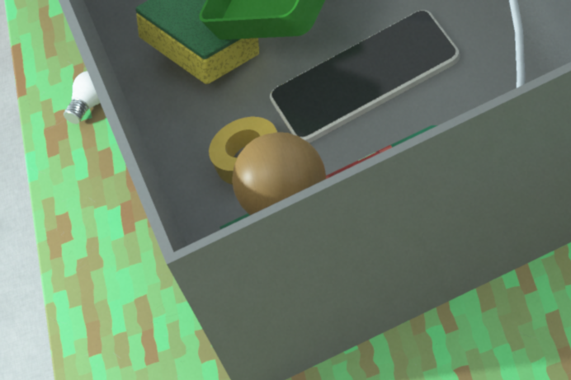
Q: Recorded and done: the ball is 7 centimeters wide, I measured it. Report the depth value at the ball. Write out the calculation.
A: Physical span = 7.0 cm, as given
Edge pixels: (233, 186), (314, 147)
Span in the image = sqrt((314 - 233)^2 + (186 - 147)^2) = 90 px
Focal length ≈ 2330 px
Depth = focal length * physical span / span in the image = 2330 * 7.0 / 90 = 181.2 cm
